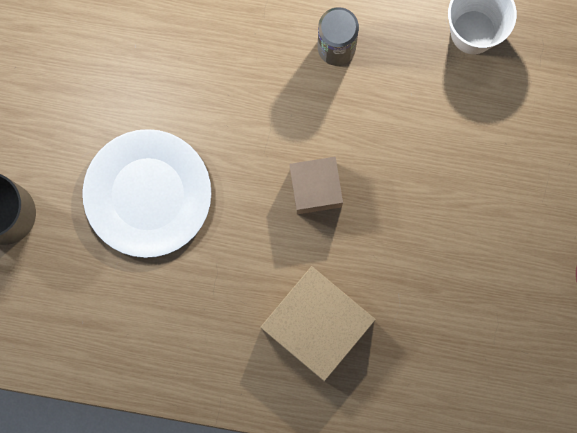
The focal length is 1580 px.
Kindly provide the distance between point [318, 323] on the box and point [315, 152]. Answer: 0.24 m.
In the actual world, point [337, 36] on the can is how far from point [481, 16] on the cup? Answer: 0.25 m.
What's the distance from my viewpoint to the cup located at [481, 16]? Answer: 2.18 m.
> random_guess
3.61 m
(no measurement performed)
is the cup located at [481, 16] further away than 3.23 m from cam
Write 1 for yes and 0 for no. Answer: 0
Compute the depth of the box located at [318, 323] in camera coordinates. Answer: 2.1 m.
